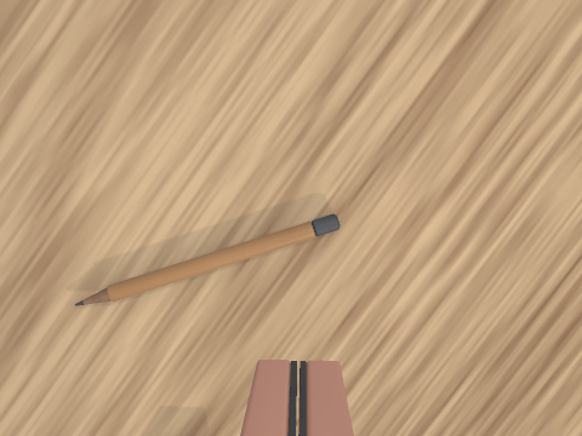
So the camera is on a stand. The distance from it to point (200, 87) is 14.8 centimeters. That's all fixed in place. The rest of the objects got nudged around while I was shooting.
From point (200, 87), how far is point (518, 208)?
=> It comes to 11.2 centimeters.
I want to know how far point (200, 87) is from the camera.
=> The answer is 14.8 centimeters.
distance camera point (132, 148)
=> 14.9 centimeters.
